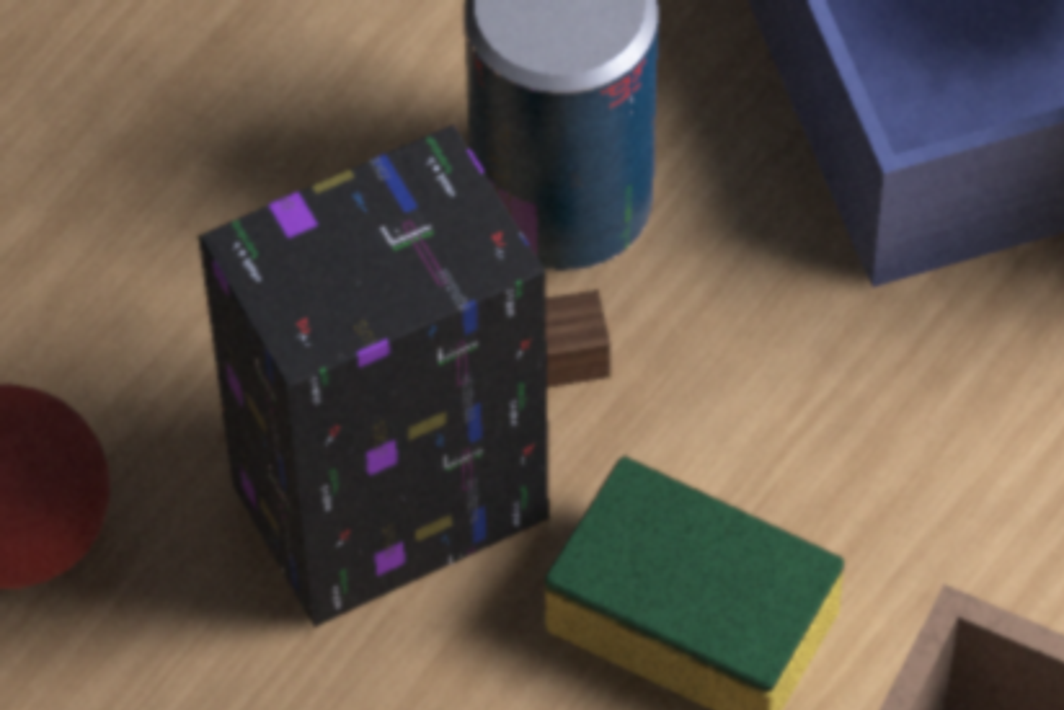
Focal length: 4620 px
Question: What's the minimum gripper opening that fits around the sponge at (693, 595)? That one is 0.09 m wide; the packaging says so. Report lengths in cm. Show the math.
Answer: Actual span = 9.0 cm (from the question)
There's nothing to calculate: the width is 9.0 cm.
